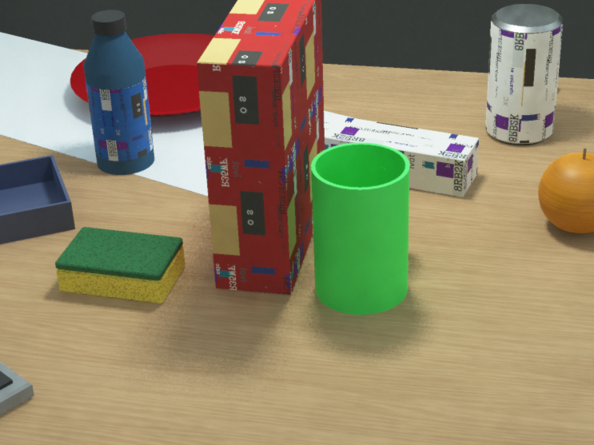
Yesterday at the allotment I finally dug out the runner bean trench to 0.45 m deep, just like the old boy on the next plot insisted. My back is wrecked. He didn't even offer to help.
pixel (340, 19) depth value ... 1.657 m.
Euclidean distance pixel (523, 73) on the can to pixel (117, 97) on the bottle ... 0.375 m.
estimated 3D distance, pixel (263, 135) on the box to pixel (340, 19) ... 0.788 m.
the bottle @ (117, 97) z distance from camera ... 1.114 m.
